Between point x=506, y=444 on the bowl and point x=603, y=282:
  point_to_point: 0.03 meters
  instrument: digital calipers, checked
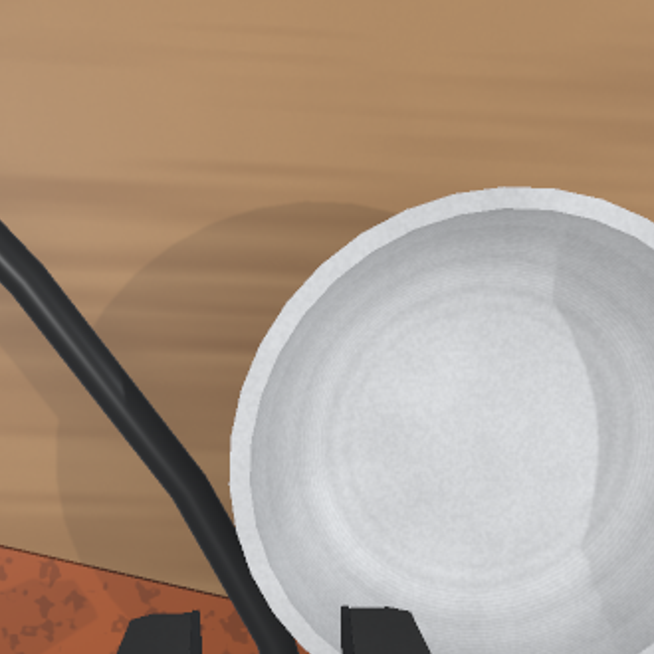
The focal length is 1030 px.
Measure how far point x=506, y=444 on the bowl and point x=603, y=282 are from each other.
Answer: 0.03 meters
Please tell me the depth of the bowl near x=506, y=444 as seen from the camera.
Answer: about 0.167 meters
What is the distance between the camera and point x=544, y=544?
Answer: about 0.171 meters
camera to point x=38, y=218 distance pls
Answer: about 0.158 meters
